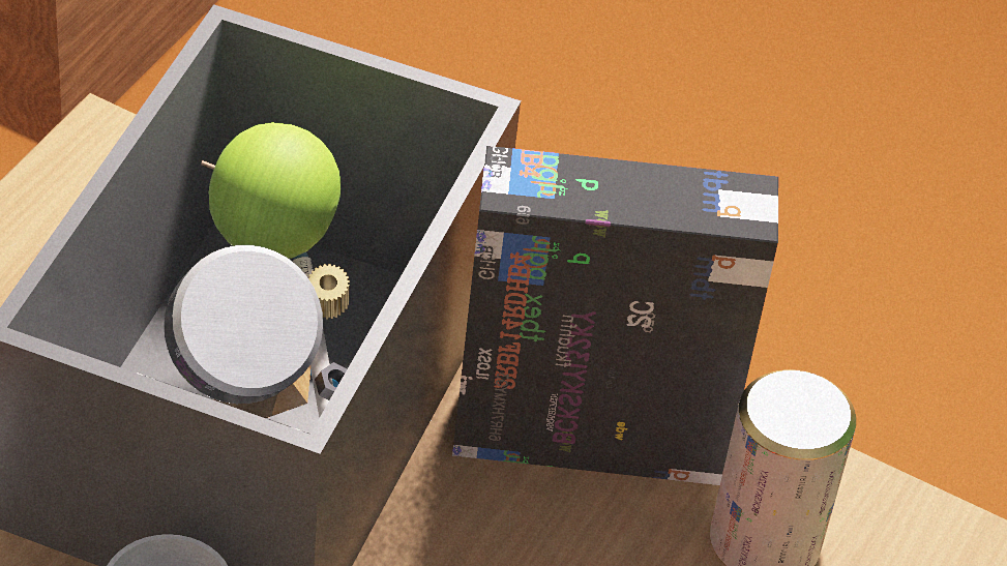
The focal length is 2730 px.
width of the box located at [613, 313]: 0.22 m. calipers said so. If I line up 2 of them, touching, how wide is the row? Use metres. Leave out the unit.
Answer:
0.44
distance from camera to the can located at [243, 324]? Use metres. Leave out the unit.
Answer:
2.03
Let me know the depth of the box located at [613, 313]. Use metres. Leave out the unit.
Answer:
2.09
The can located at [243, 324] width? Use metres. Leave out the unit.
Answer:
0.12
